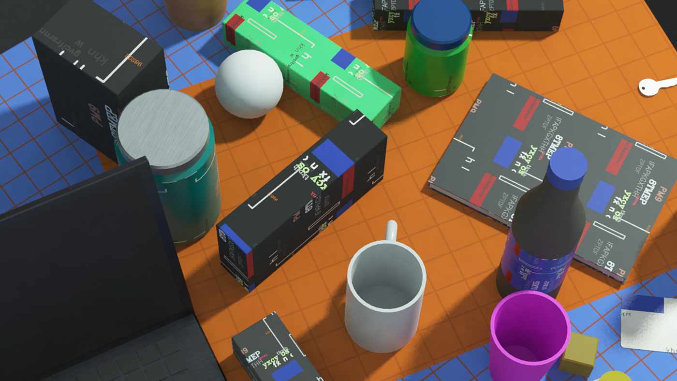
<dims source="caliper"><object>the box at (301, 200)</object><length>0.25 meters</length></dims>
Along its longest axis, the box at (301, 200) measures 0.25 meters.
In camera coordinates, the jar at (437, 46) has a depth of 1.75 meters.
